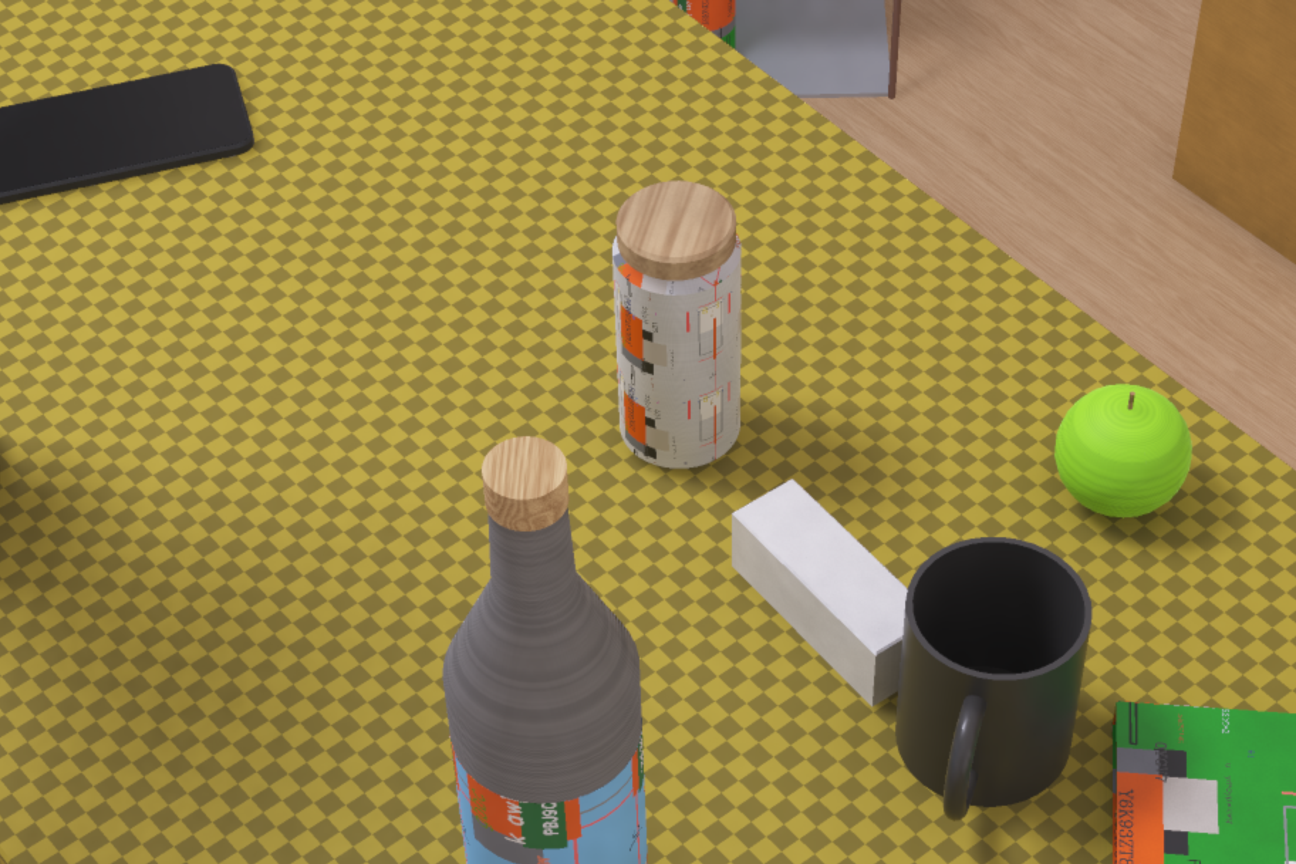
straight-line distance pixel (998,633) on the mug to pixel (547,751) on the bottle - 0.305 meters
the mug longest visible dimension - 0.12 meters
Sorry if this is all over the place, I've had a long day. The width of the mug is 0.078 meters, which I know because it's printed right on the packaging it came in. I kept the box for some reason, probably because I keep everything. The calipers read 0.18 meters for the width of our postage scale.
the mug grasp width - 0.078 meters
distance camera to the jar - 1.276 meters
